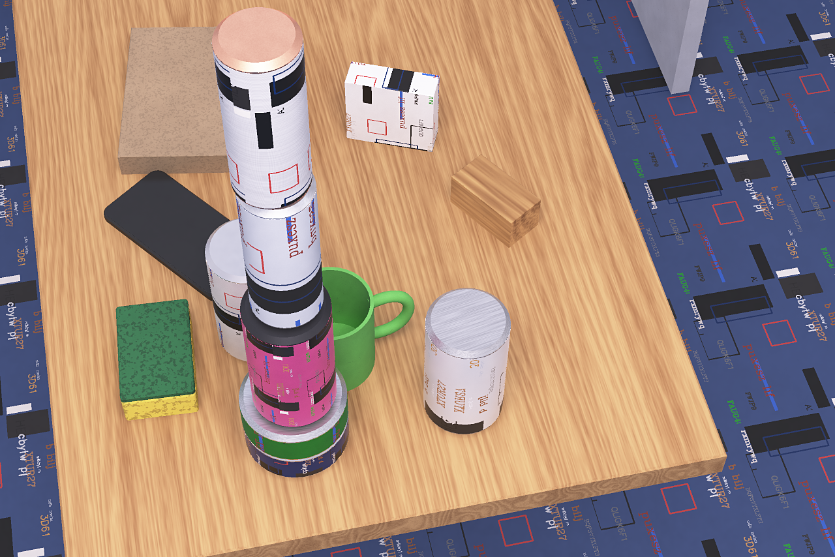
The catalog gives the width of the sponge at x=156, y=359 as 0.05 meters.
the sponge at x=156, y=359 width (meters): 0.05
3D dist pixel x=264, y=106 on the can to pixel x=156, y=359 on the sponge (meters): 0.34
